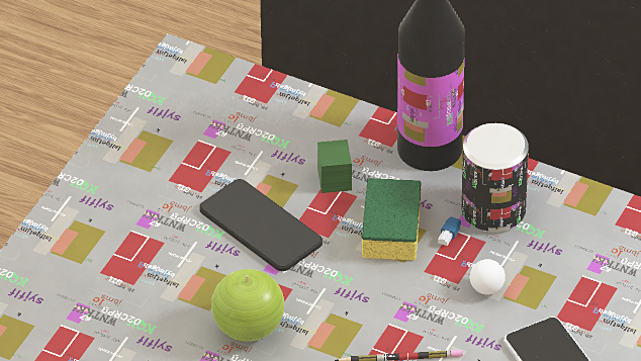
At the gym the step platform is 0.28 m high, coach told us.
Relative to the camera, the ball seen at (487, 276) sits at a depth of 4.7 m.
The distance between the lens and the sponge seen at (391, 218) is 4.7 m.
